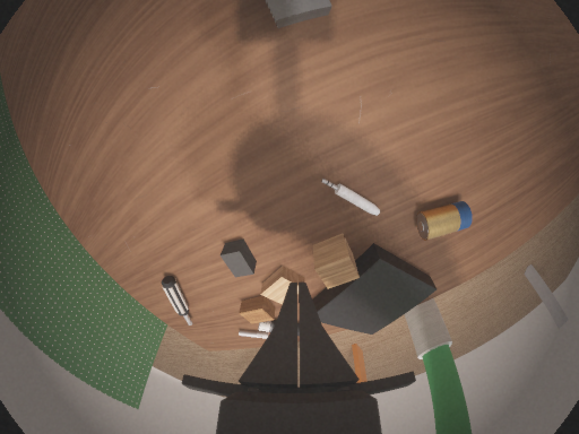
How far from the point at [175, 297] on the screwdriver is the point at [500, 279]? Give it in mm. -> About 2295 mm
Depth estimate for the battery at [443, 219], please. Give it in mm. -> About 146 mm
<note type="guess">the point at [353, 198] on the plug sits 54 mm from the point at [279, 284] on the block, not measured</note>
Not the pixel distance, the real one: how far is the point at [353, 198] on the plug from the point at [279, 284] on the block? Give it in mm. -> About 108 mm
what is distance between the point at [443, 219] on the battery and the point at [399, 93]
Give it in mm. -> About 107 mm
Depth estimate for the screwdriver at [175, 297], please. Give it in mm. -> About 225 mm
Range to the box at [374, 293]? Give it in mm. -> About 195 mm
